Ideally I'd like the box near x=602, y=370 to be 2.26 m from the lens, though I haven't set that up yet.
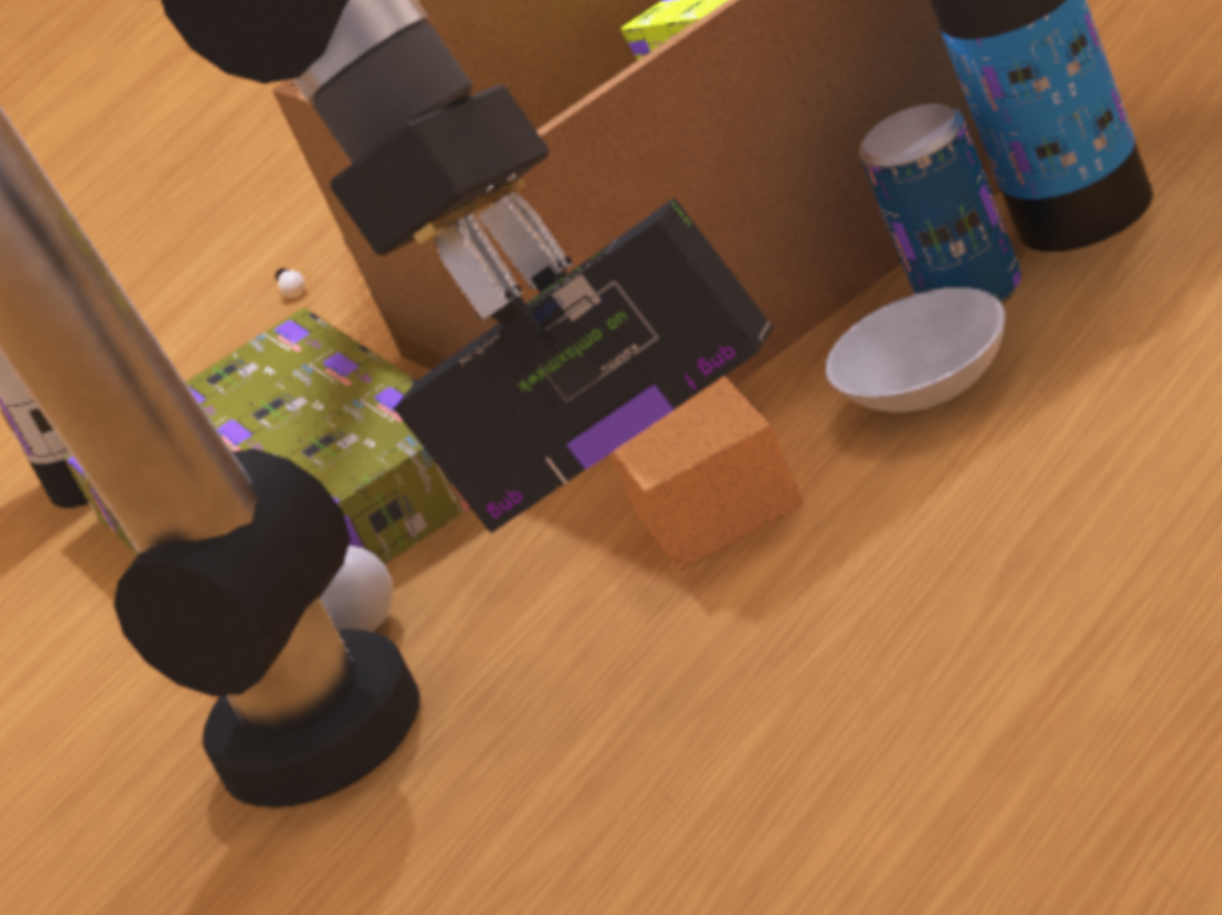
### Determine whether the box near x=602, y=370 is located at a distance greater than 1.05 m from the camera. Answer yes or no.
Yes

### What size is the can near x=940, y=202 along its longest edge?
The longest visible dimension of the can near x=940, y=202 is 0.12 m.

